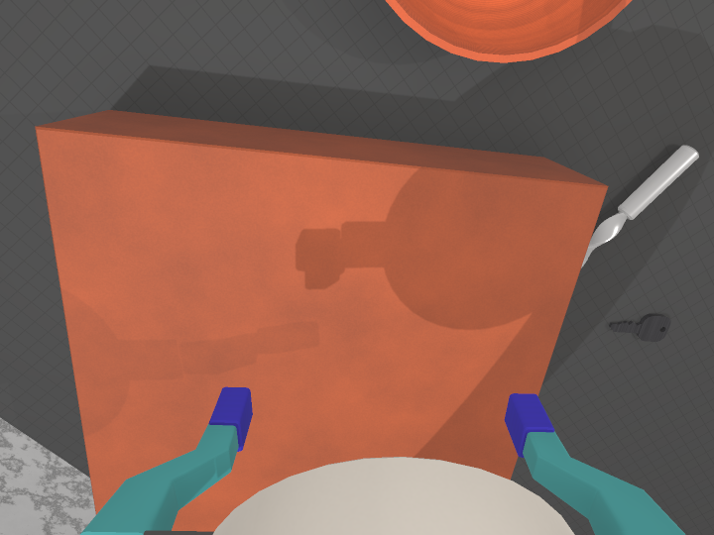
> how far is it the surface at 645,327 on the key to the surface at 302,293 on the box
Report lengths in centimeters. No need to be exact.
23
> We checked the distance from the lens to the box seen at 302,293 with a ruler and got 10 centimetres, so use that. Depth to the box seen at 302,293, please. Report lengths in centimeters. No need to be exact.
10
